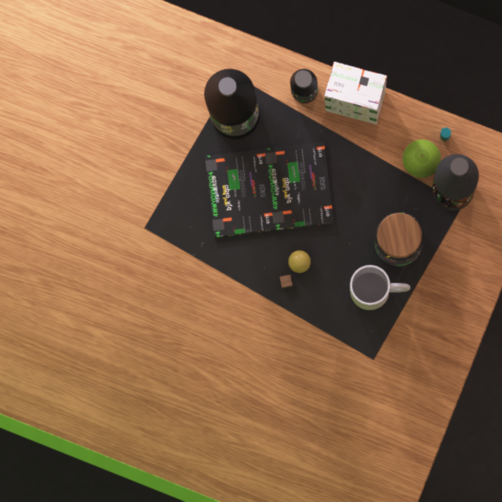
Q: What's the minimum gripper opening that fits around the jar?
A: roughly 0.08 metres
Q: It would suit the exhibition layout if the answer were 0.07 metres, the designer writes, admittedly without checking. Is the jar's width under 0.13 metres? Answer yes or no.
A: yes
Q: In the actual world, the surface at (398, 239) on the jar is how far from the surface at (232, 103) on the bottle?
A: roughly 0.39 metres
